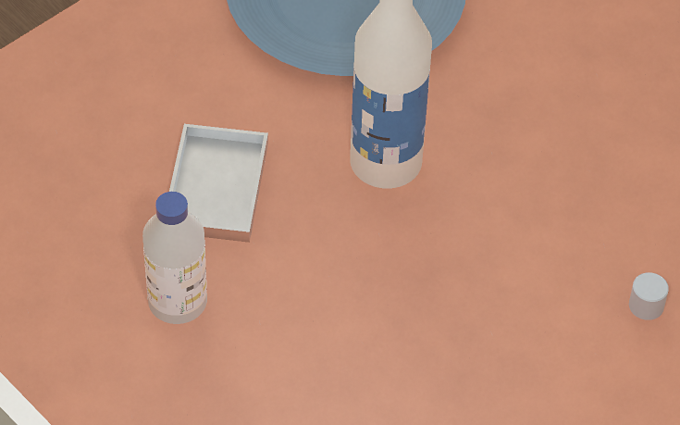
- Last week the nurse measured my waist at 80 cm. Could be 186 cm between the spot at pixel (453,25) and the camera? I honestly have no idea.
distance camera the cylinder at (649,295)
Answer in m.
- Roughly 2.13 m
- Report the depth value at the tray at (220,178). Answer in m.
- Roughly 2.25 m
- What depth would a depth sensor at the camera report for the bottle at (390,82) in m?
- Roughly 2.12 m
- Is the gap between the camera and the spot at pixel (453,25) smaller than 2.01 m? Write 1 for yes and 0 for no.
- 0
